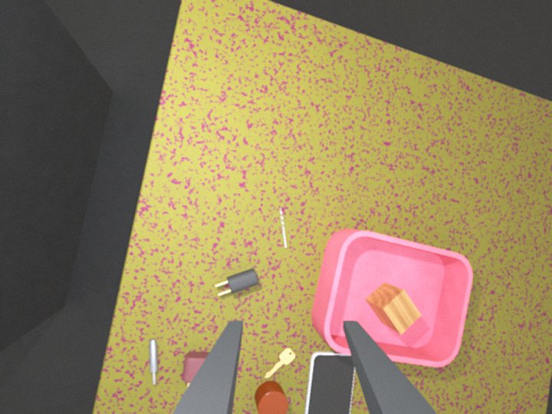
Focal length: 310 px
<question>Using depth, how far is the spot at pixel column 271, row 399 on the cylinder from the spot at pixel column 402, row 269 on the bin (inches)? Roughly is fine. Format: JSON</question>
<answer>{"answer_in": 11}</answer>
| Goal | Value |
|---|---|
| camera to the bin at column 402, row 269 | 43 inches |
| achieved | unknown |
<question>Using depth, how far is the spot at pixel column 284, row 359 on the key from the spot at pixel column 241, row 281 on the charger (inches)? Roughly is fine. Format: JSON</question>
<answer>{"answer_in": 5}</answer>
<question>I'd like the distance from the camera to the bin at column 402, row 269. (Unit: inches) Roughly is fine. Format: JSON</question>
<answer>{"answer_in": 20}</answer>
